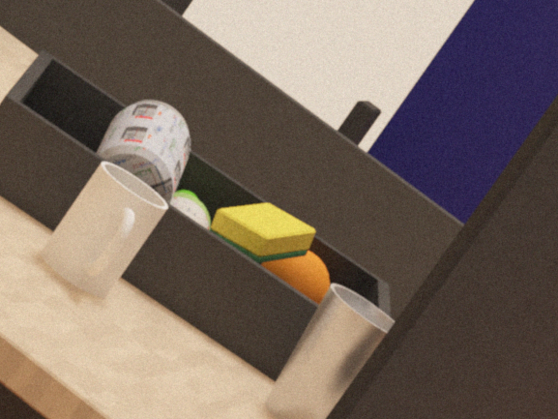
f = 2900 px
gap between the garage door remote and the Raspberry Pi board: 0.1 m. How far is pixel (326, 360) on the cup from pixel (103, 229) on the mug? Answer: 0.21 m
